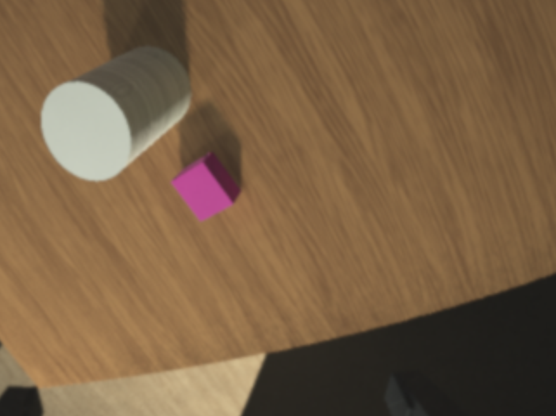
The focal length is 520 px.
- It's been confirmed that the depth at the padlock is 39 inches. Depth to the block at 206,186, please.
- approximately 11.5 inches
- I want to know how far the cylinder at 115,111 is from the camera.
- approximately 8.5 inches
